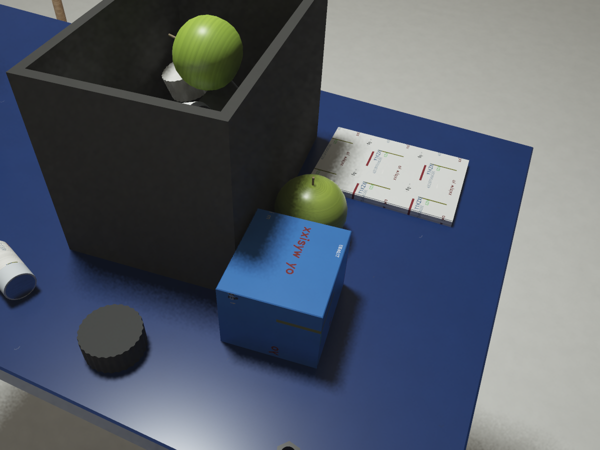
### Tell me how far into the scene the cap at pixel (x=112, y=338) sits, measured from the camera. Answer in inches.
It's 20.5 inches away.

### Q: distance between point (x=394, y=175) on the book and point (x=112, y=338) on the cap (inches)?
Close to 15.7 inches.

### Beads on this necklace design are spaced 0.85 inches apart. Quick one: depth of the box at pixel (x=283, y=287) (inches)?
About 19.7 inches.

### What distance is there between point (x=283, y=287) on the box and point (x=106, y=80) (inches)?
11.8 inches or so.

